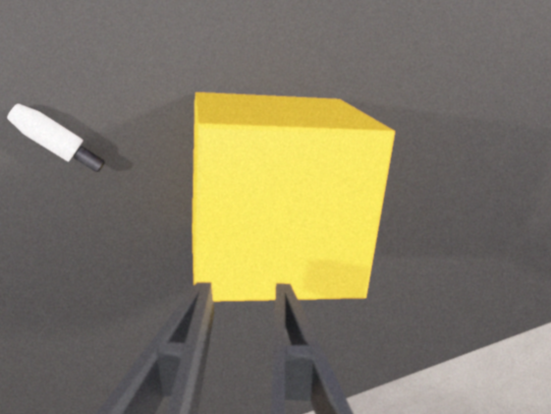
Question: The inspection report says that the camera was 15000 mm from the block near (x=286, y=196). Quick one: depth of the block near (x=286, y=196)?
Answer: About 139 mm, going by the photo. Is 15000 mm a typo?

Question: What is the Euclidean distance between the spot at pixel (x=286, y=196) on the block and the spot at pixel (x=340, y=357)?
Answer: 129 mm or so.

